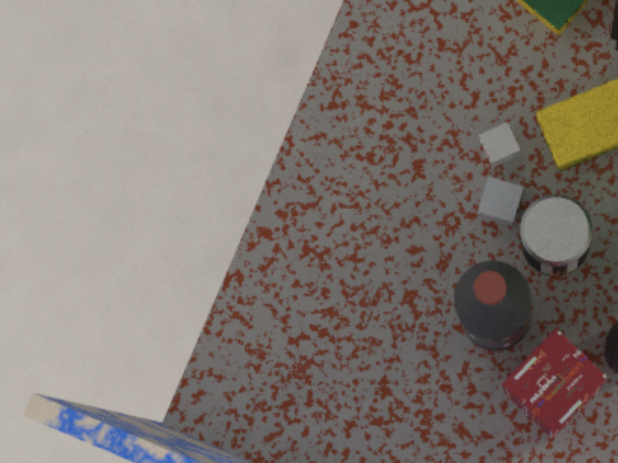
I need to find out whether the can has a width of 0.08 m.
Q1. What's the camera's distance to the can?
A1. 2.25 m.

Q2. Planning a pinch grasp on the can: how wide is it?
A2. 0.07 m.

